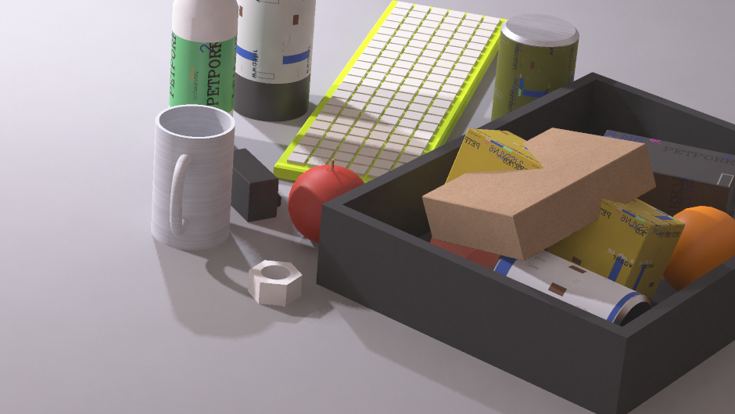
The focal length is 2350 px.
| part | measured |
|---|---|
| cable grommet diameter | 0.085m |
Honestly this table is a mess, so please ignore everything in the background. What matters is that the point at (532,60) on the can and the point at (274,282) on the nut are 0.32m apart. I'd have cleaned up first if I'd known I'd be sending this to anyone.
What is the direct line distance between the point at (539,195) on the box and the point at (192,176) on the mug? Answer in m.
~0.24m
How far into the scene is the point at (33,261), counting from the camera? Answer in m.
~1.55m
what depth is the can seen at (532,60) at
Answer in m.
~1.73m
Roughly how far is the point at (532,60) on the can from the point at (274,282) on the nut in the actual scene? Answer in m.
0.32m
